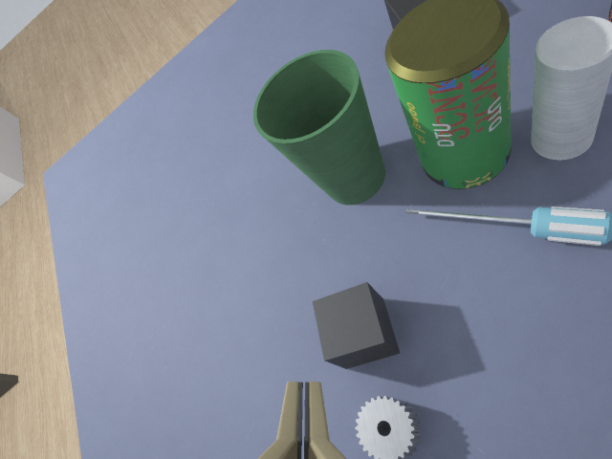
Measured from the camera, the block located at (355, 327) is 9.9 inches away.
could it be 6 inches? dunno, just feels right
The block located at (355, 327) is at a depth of 9.9 inches.
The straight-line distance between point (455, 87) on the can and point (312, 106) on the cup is 5.2 inches.
